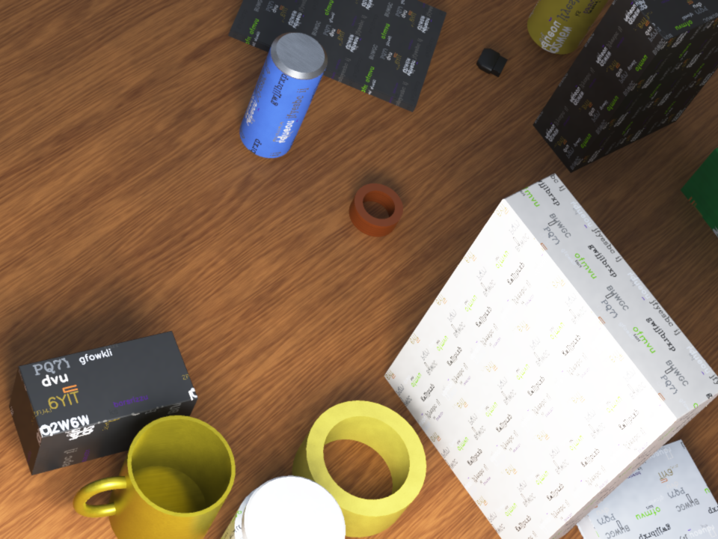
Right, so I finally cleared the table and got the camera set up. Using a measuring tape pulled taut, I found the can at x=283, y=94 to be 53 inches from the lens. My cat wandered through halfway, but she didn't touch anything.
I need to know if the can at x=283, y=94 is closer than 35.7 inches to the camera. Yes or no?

No

